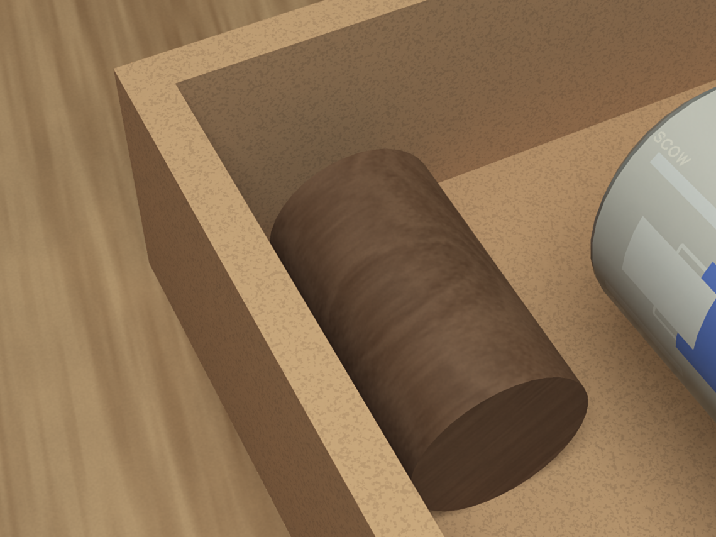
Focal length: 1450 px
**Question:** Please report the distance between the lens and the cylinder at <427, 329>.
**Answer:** About 33.7 cm from the camera.

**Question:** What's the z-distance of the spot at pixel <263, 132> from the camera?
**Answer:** 37.9 cm from the camera.

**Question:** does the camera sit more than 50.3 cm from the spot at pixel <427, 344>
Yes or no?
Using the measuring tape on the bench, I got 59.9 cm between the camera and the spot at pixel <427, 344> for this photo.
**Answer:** Yes.

